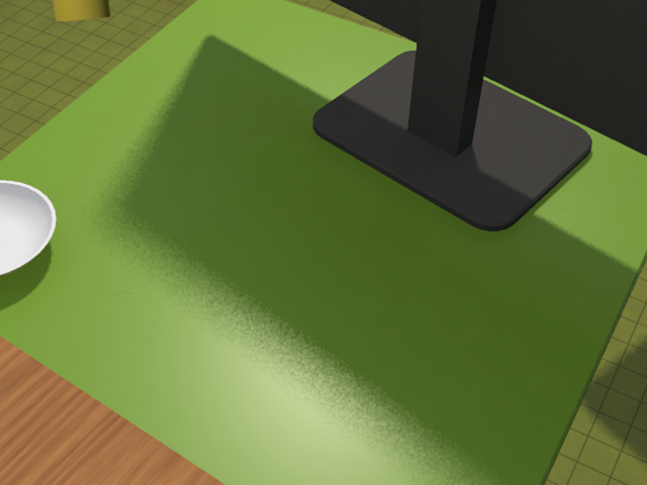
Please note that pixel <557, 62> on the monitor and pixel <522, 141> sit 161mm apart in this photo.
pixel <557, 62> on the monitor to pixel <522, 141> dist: 161mm.
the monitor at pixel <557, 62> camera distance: 960mm.
